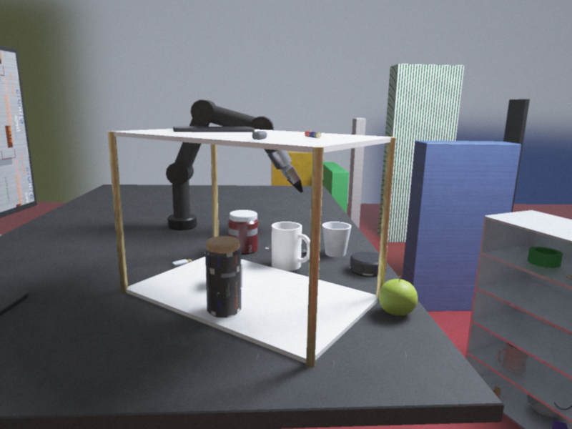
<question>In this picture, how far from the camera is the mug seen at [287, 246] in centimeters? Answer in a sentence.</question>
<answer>Its depth is about 98.4 cm.</answer>
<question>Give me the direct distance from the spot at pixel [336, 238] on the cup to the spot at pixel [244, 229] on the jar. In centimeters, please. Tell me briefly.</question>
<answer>~23.3 cm</answer>
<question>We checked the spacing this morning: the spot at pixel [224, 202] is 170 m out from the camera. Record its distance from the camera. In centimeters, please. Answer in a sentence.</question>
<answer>About 169.4 cm, going by the photo. Is 170 m a typo?</answer>
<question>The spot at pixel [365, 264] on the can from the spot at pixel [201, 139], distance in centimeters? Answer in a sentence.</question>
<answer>I get 48.7 cm.</answer>
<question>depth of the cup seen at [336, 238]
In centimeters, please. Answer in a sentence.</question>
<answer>The cup seen at [336, 238] sits about 107.7 cm away.</answer>
